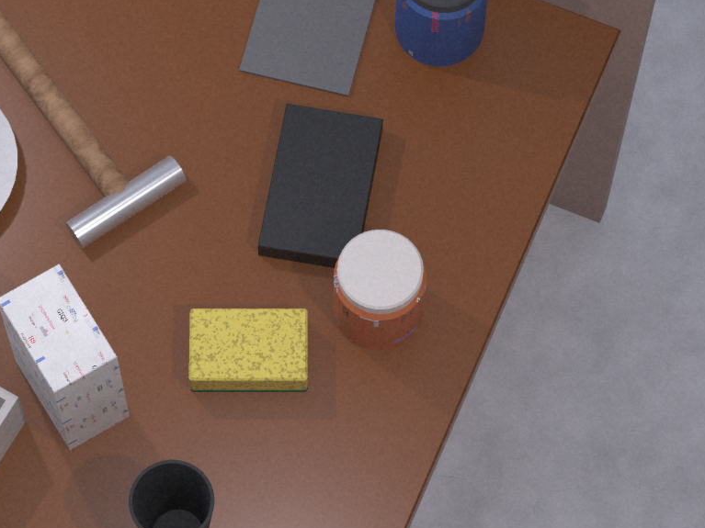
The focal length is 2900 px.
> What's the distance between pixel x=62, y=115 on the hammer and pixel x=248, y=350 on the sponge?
About 28 centimetres.
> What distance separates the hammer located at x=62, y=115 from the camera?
About 255 centimetres.
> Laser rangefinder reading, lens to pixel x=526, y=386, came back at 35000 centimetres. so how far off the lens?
It looks closer to 315 centimetres, so I'd double-check that 35000 centimetres.
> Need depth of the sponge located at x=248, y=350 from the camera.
About 247 centimetres.
